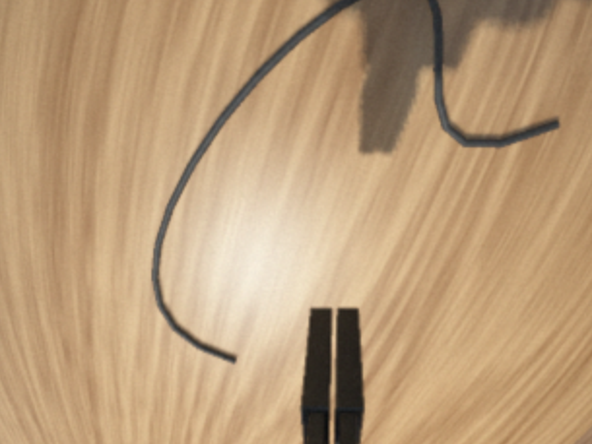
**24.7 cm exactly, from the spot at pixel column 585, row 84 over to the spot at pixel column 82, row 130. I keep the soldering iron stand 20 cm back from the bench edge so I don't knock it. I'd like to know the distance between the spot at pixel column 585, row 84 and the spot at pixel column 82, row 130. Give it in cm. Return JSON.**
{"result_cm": 24.7}

